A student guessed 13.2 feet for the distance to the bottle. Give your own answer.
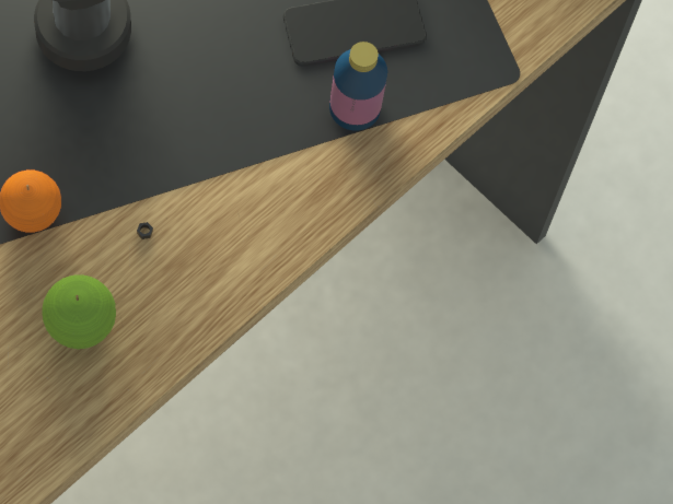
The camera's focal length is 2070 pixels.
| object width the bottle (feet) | 0.2 |
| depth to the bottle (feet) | 7.3 |
